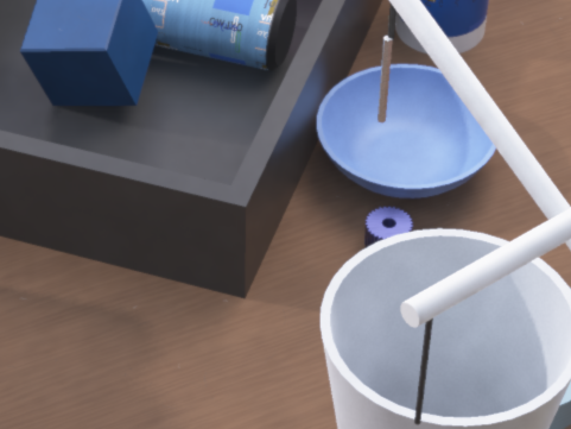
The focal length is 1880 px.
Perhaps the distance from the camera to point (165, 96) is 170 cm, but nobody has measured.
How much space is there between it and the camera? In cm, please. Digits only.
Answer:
120.2
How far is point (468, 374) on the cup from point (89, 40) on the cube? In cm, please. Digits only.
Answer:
54.1
